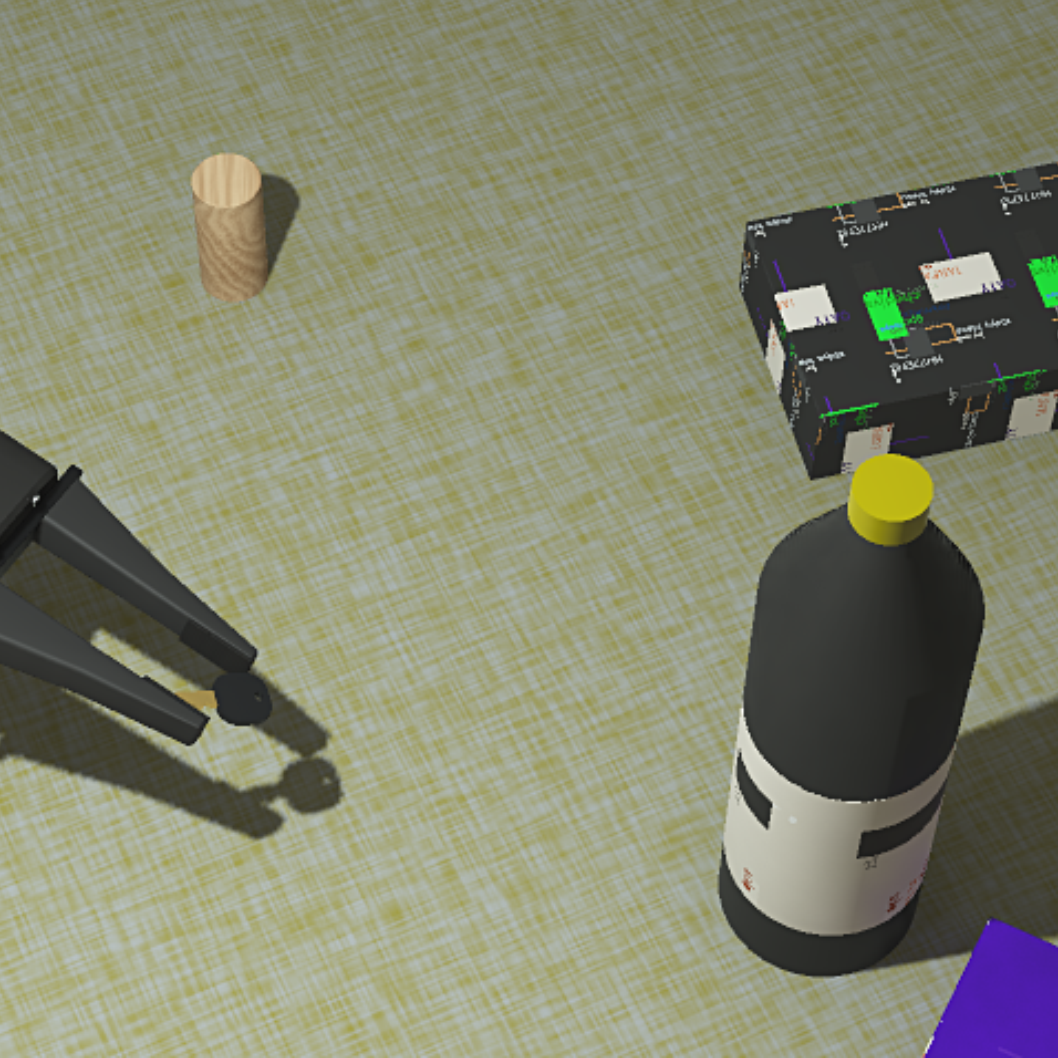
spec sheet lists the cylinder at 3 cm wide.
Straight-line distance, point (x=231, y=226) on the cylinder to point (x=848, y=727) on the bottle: 45 cm.
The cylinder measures 3 cm across.
